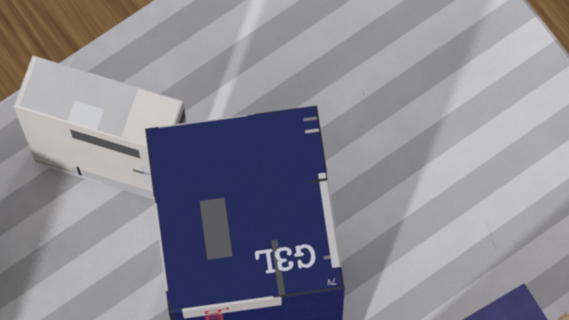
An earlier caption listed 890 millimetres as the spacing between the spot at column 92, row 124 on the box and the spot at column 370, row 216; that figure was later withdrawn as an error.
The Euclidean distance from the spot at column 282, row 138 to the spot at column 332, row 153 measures 201 millimetres.
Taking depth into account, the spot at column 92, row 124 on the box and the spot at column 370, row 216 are 156 millimetres apart.
